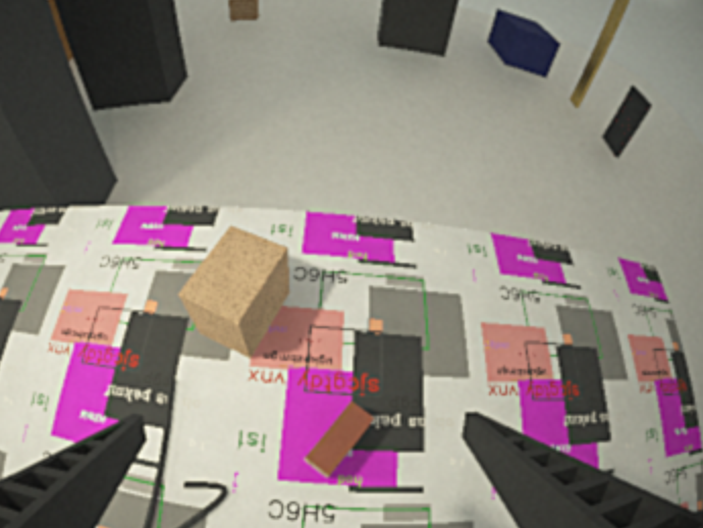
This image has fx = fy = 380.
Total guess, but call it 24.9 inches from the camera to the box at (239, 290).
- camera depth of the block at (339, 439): 11.4 inches
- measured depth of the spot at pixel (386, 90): 80.1 inches
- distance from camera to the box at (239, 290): 12.1 inches
